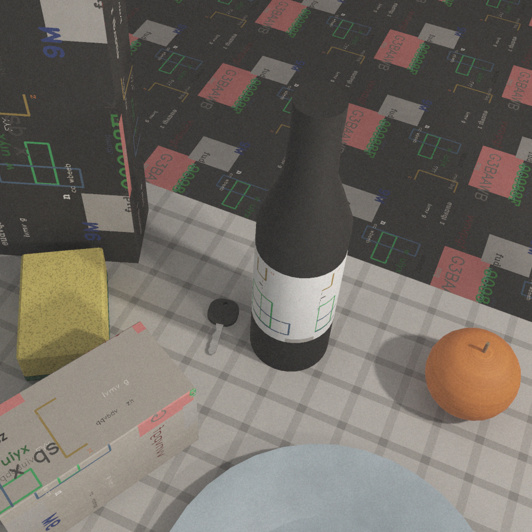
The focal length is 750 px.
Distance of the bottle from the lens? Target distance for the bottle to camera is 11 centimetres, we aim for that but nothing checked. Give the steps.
Real size ≈ 5.8 cm
Opposite edges: (256, 216), (350, 235)
Size in the image = √((350 − 256)² + (235 − 216)²) = 96 px
Depth = focal length × real size ÷ size in the image = 750 × 5.8 ÷ 96 = 45.3 cm
